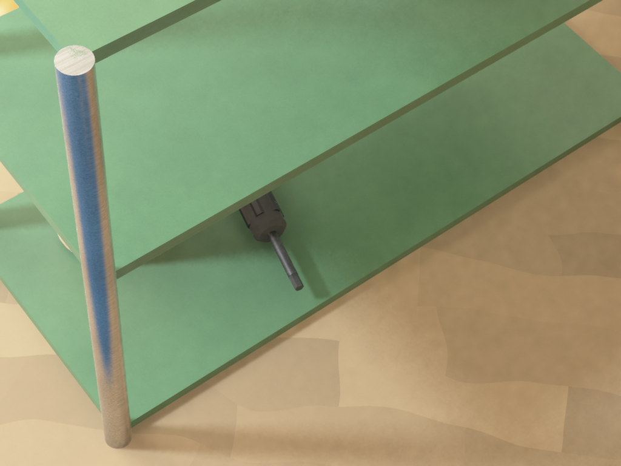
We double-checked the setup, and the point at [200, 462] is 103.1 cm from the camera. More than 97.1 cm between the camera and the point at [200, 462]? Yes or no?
yes

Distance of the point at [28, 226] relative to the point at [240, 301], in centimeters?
18.2 cm

